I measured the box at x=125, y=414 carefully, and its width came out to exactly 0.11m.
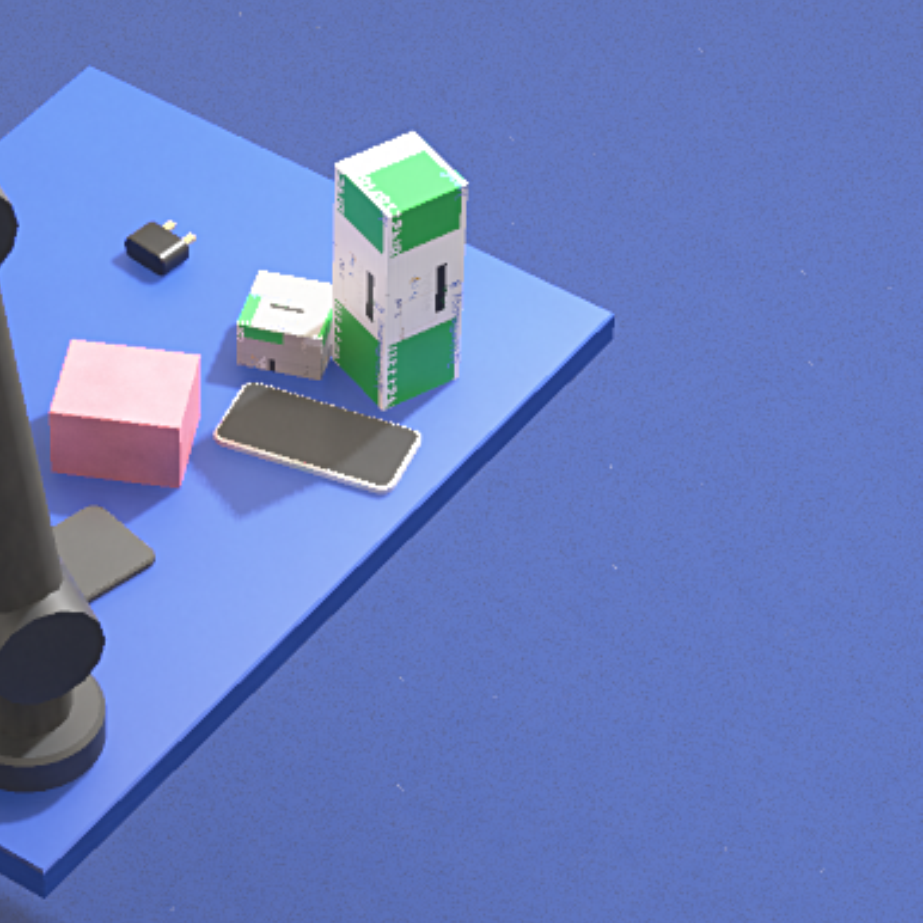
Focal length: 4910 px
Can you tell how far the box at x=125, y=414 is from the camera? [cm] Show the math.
Physical span ≈ 11.0 cm (given)
Endpoints: (51, 404), (196, 422)
Span in the image = √((196 - 51)² + (422 - 404)²) = 146 px
Depth = focal length × physical span / span in the image = 4910 × 11.0 / 146 = 369.9 cm
